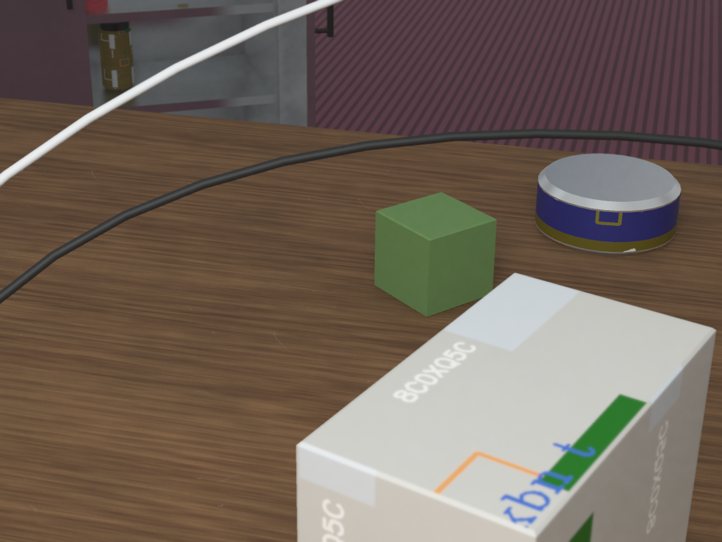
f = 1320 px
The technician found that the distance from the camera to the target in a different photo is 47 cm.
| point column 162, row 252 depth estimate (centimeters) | 77.1 |
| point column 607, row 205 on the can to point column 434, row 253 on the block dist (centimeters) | 12.8 |
